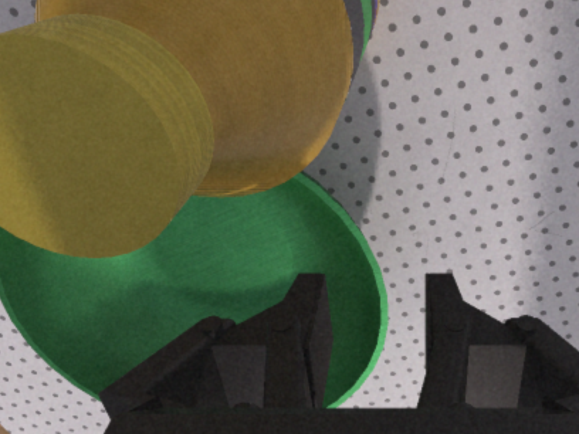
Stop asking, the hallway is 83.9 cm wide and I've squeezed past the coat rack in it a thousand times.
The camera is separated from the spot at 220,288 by 27.8 cm.
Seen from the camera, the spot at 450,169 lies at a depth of 22.3 cm.
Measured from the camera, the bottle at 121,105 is 6.9 cm away.
